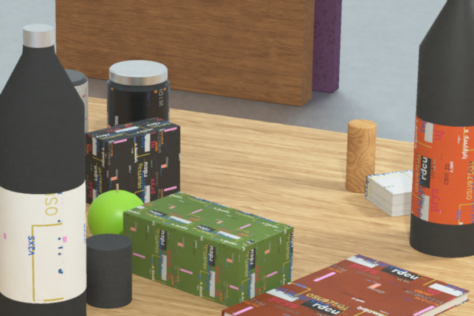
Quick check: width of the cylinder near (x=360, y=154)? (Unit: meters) about 0.03 m
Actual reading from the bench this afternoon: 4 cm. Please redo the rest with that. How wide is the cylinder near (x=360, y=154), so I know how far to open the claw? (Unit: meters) 0.04 m
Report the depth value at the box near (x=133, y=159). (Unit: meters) about 2.66 m
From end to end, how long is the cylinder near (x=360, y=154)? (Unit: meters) about 0.11 m
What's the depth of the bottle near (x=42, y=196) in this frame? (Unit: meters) about 2.18 m
